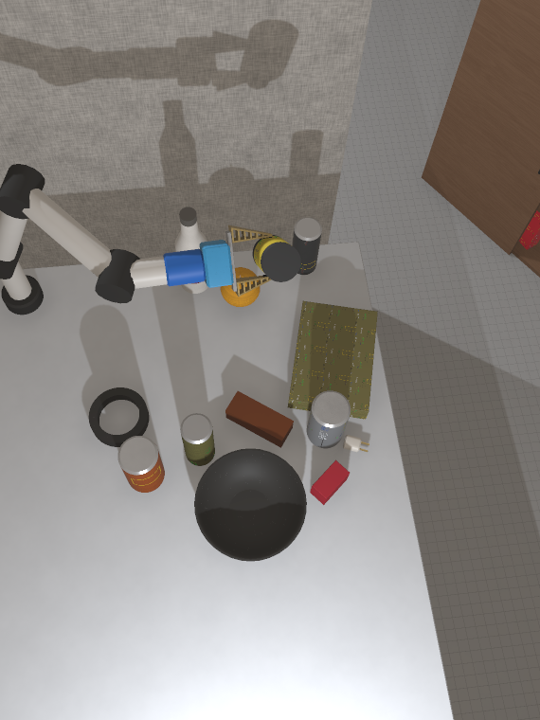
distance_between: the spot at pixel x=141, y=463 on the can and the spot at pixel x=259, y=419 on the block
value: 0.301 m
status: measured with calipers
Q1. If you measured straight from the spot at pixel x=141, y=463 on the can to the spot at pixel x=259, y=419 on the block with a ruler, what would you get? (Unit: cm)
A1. The vector from the spot at pixel x=141, y=463 on the can to the spot at pixel x=259, y=419 on the block has a length of 30.1 cm.

